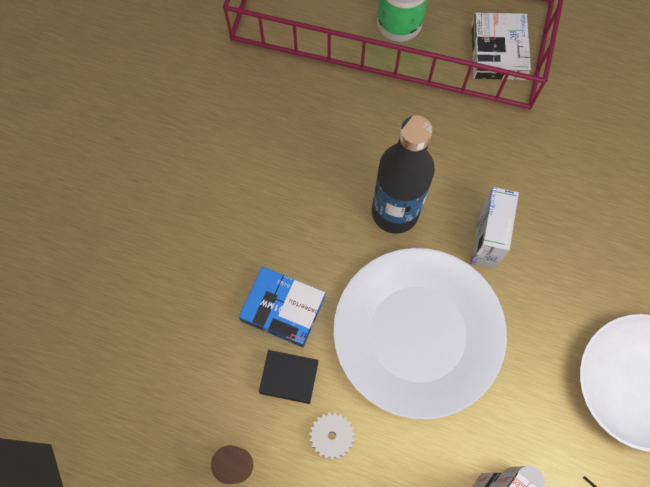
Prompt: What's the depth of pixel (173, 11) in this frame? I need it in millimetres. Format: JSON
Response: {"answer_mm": 1027}

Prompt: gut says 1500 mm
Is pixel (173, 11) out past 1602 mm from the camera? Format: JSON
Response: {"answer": false}

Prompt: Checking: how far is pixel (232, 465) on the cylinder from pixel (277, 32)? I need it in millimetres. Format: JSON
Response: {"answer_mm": 568}

